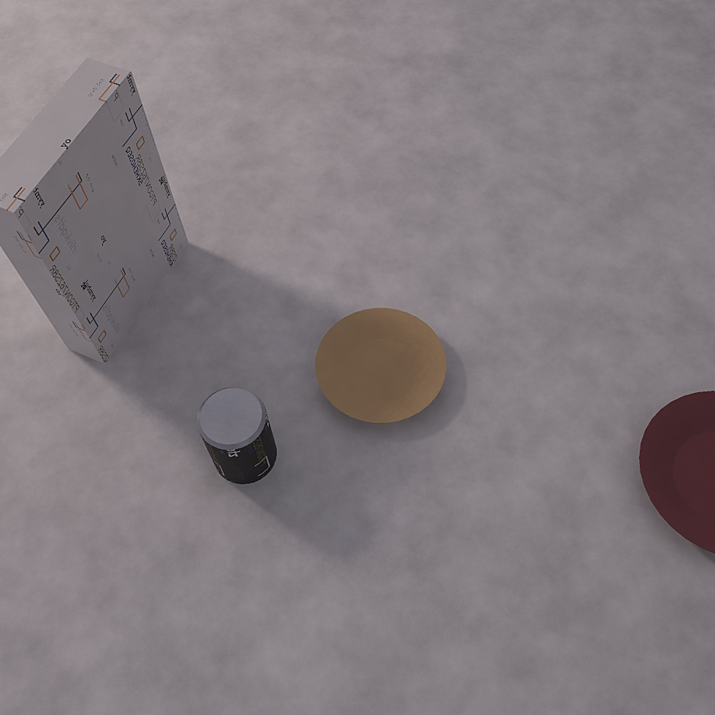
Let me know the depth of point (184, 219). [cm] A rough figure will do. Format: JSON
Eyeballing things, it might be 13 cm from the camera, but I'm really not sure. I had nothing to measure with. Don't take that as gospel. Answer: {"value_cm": 116}
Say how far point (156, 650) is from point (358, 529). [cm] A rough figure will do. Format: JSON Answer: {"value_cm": 25}
